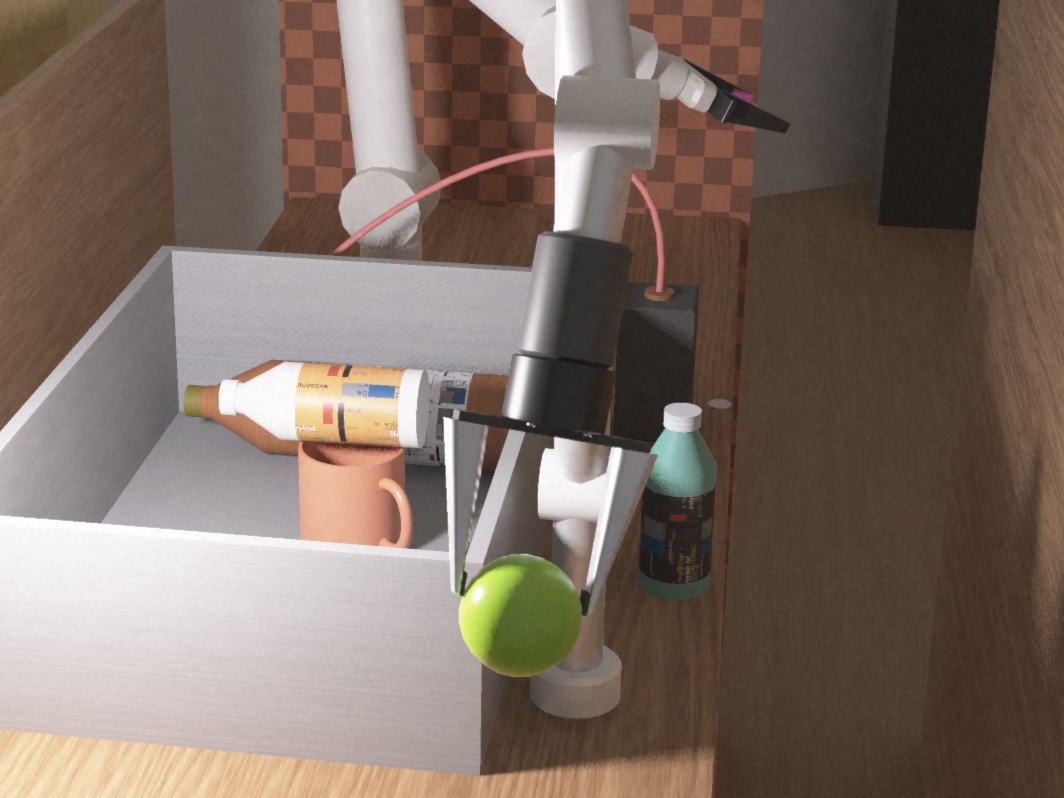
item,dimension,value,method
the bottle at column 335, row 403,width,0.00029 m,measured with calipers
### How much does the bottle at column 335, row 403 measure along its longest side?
around 0.18 m

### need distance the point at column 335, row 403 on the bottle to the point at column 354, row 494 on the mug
Approximately 0.08 m.

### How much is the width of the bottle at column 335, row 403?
About 0.06 m, going by the photo. Is 0.00029 m a typo?

